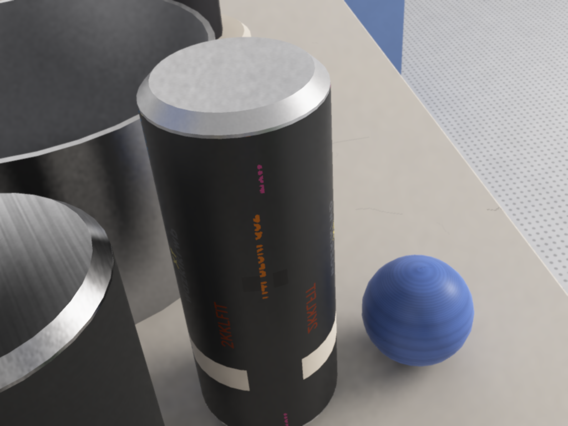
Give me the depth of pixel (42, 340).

141 mm, roughly.

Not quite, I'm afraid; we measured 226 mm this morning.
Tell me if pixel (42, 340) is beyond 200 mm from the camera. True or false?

True

